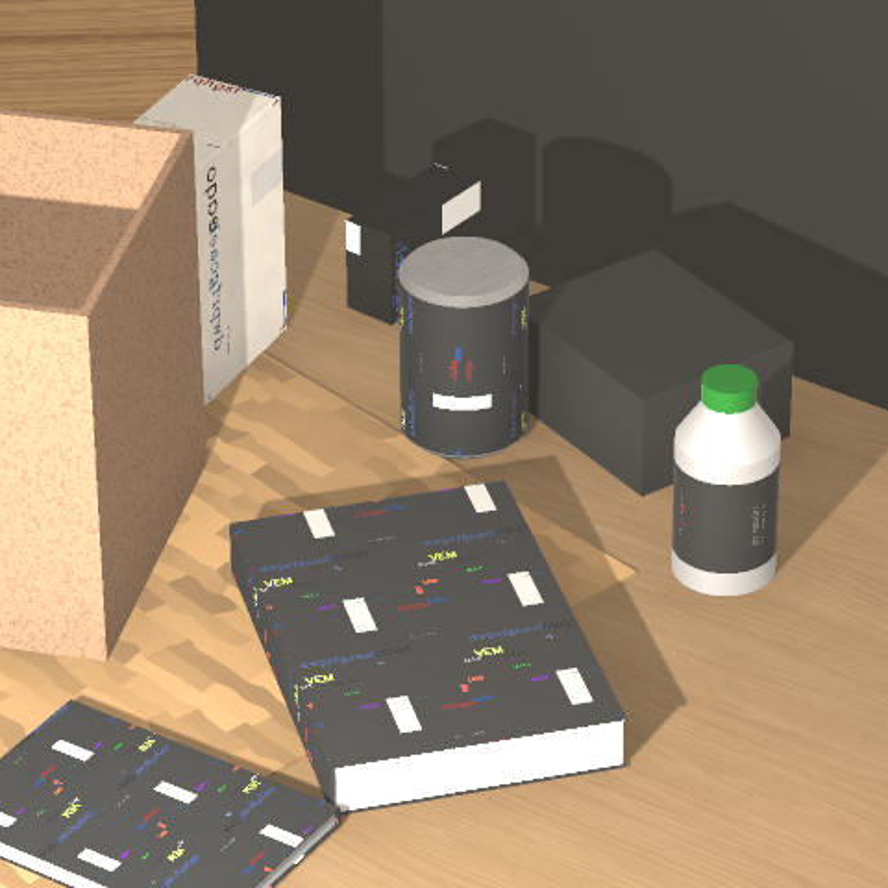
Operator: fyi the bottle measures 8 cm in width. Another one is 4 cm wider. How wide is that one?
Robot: 12 cm
